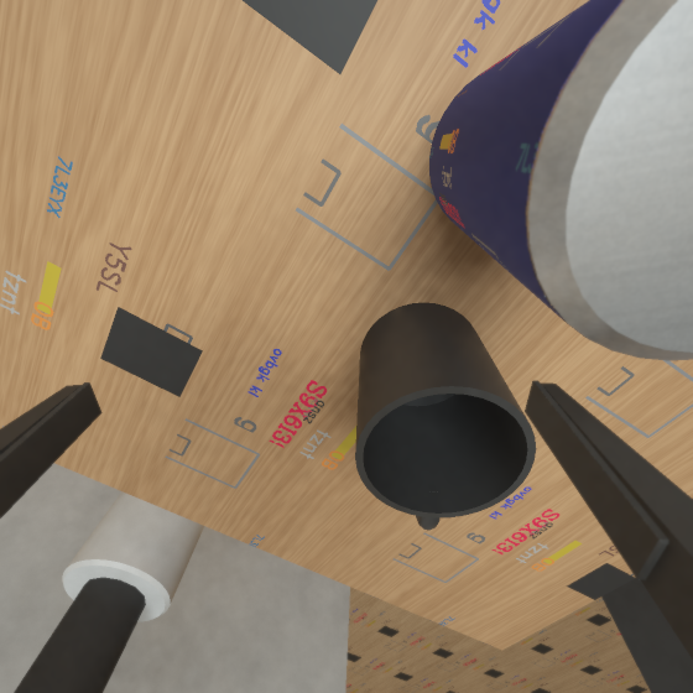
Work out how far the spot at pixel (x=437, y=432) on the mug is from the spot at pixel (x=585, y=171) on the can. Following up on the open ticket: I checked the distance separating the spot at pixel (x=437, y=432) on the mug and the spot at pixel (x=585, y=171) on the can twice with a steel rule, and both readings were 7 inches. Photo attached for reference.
7 inches.

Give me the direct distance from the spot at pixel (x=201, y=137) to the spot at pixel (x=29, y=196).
4 inches.

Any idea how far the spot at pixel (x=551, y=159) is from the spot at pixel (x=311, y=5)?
6 inches.

